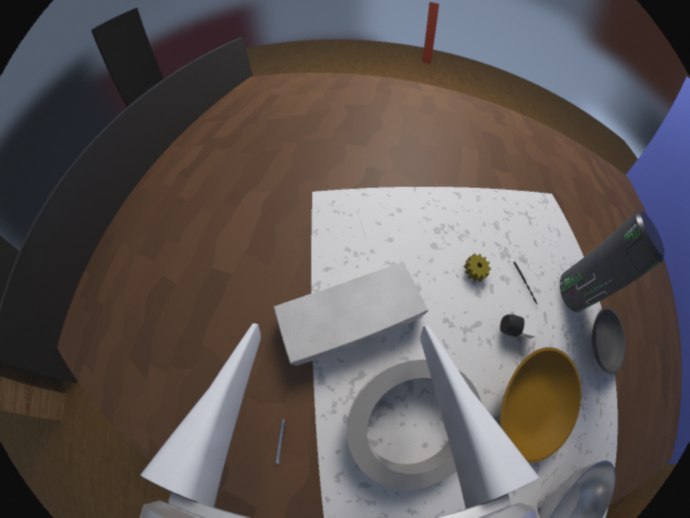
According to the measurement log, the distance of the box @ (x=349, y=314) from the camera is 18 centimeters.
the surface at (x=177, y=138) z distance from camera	37.3 centimeters
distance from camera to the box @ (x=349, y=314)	18 centimeters
